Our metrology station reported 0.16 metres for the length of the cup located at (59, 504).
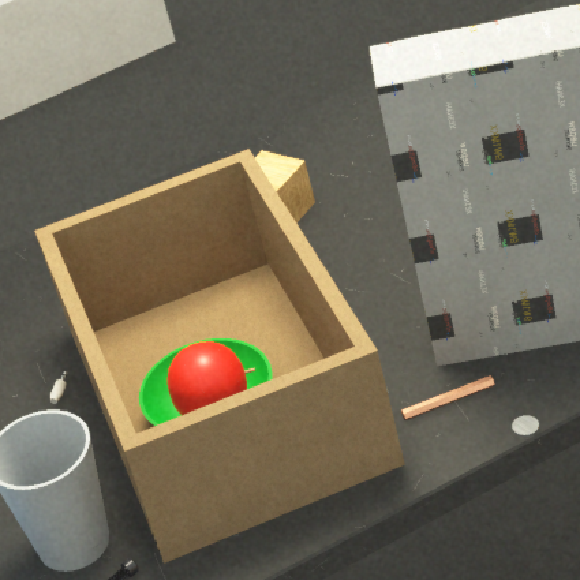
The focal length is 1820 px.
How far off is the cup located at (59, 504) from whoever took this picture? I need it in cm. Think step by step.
Actual size = 16.0 cm (given)
Edges: (30, 414), (62, 571)
Size in pixels = √((62 - 30)² + (571 - 414)²) = 160 px
Depth = focal length · actual size / size in pixels = 1820 · 16.0 / 160 = 182.0 cm
